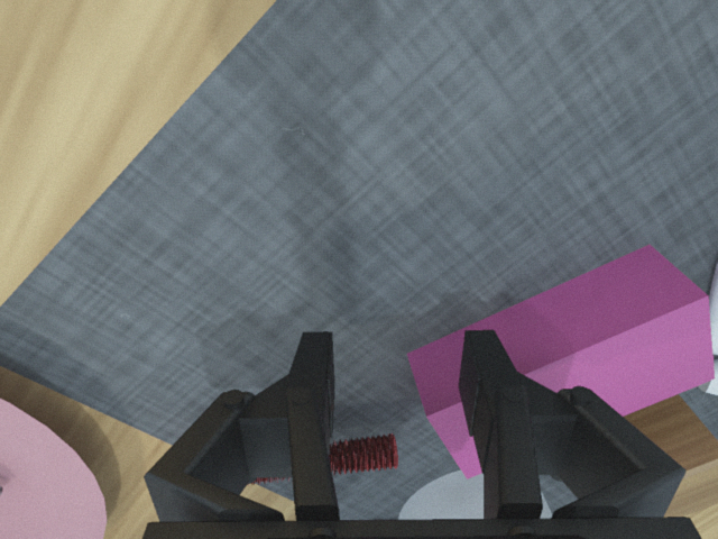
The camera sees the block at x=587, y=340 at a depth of 147 mm.
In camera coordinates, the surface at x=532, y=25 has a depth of 120 mm.
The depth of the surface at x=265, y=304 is 155 mm.
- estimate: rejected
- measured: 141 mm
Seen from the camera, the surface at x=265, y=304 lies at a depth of 141 mm.
